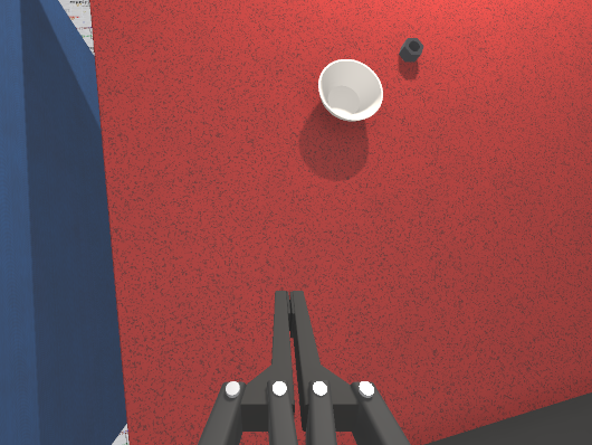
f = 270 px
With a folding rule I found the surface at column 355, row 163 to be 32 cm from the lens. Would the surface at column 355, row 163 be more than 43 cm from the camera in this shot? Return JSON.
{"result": false}
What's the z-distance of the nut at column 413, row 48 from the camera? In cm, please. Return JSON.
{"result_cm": 37}
